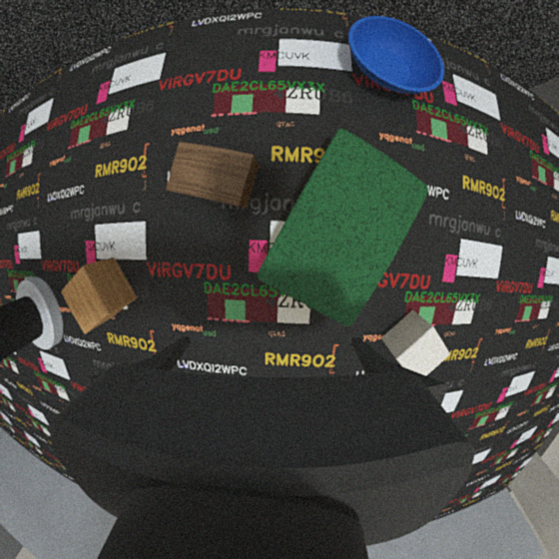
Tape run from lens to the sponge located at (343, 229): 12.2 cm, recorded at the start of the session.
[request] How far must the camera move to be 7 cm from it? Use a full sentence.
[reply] Going by the figure you gave, it's 5.2 cm.
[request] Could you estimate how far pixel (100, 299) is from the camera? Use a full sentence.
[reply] Pixel (100, 299) has a depth from the camera of 12.6 cm.
